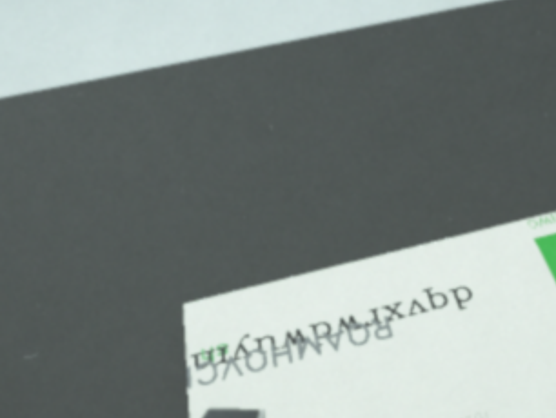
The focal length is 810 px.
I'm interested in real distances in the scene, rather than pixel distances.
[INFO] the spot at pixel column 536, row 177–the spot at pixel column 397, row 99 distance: 9.5 centimetres
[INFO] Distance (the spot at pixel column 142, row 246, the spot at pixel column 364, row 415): 15.5 centimetres
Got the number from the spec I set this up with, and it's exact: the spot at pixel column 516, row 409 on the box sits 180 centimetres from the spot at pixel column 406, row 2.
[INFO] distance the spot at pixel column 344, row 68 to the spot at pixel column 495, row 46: 8.6 centimetres
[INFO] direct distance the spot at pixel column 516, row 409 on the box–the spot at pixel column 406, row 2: 180 centimetres
